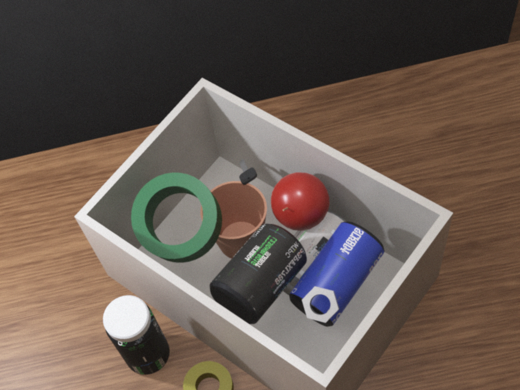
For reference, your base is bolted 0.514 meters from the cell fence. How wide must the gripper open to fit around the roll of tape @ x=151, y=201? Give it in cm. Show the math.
Depth ≈ 105.4 cm
Edge pixels: (144, 185), (208, 250)
Size in the image = sqrt((208 - 144)^2 + (250 - 185)^2) = 91 px
Focal length ≈ 820 px
Physical size = depth * size in the image / focal length = 105.4 * 91 / 820 = 11.7 cm
